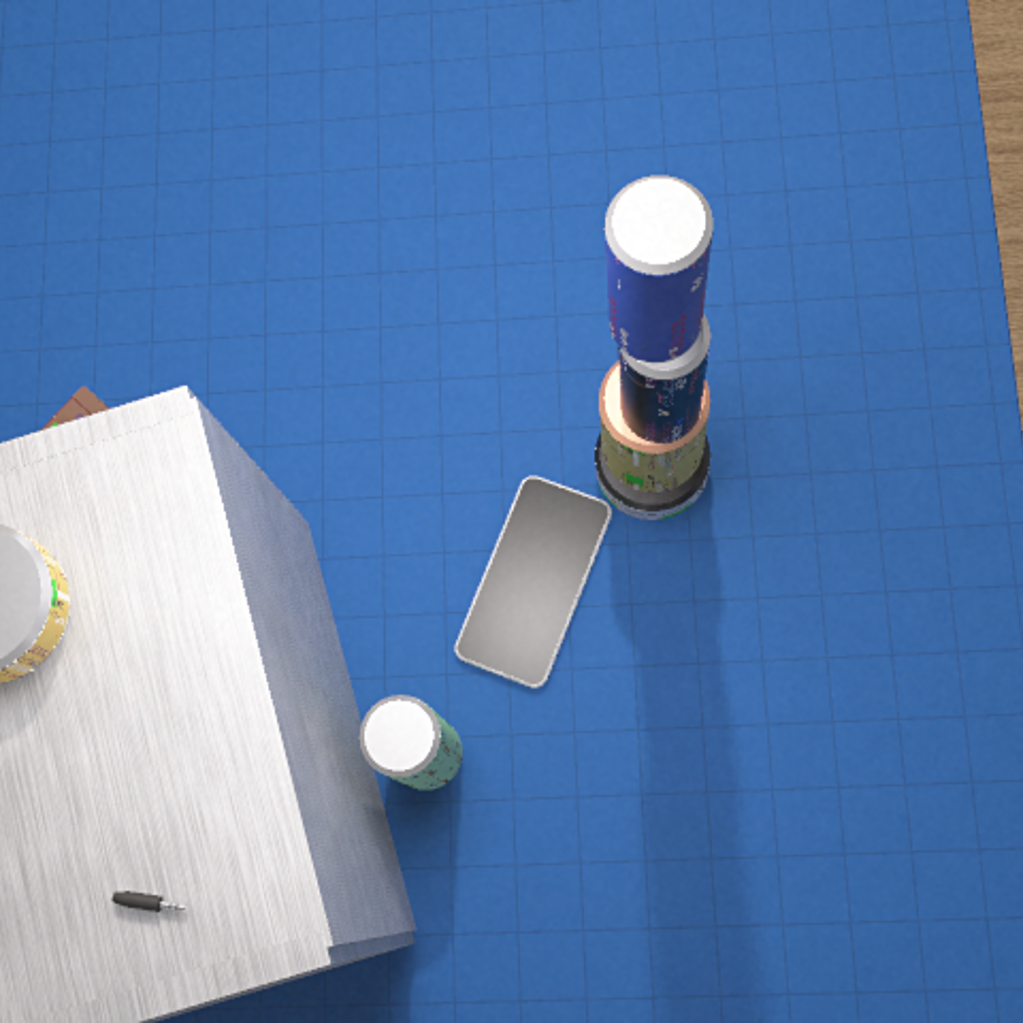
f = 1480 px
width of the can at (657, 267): 48 millimeters.
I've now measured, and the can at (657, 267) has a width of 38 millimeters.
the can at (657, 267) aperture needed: 38 millimeters.
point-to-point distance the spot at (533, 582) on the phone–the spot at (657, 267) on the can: 329 millimeters.
